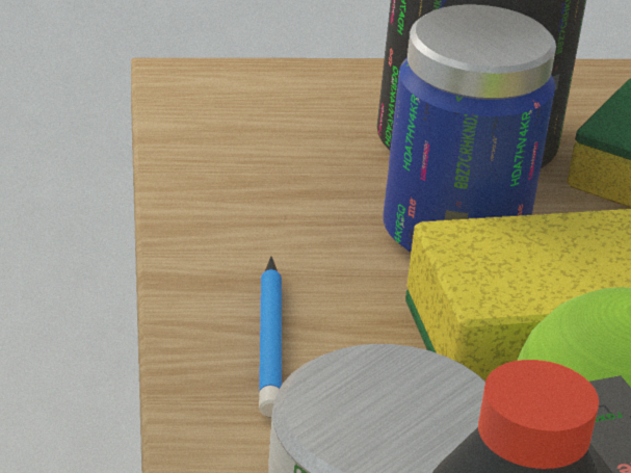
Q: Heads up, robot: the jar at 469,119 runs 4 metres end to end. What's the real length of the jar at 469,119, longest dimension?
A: That 4 metres doesn't fit this picture. I'd estimate 0.091 metres.
